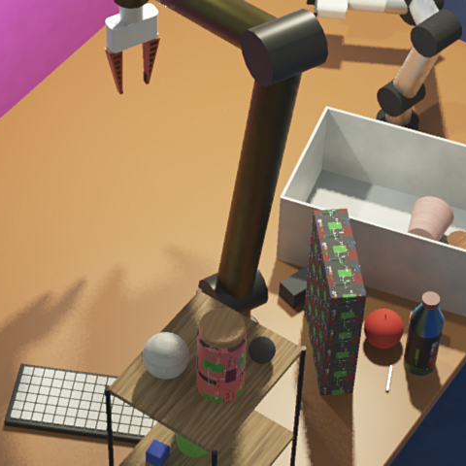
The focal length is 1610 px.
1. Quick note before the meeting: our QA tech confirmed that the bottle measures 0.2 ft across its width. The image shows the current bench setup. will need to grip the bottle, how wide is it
0.2 ft, as you mentioned.
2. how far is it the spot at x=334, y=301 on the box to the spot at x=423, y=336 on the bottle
Straight line: 0.8 ft.
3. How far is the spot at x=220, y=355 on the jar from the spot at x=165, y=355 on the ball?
Straight line: 0.4 ft.
